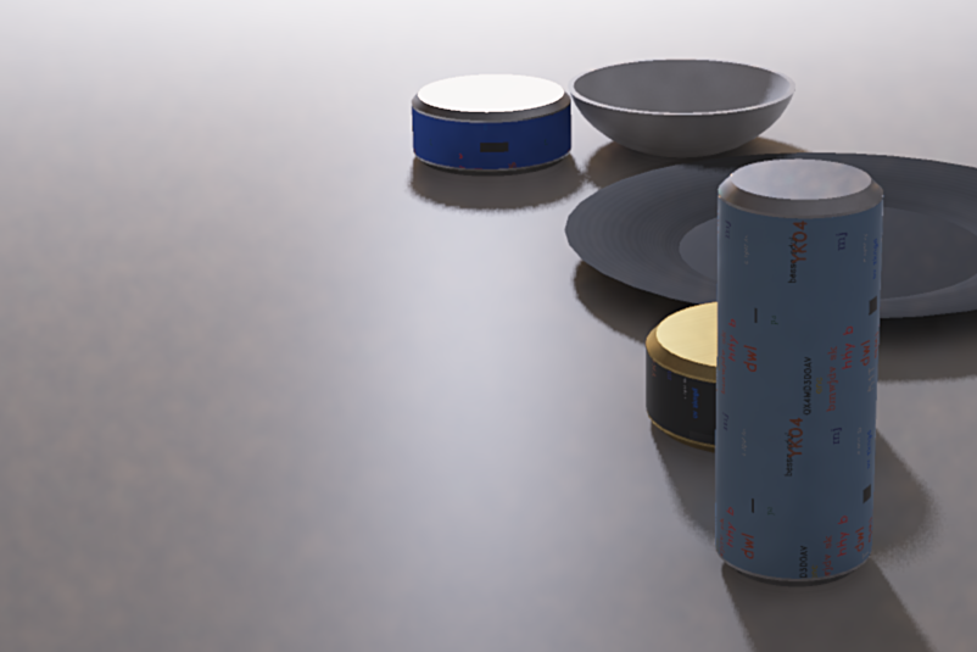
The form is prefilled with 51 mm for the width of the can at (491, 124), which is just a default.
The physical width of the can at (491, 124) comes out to 83 mm.
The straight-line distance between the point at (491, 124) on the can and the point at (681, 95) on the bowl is 152 mm.
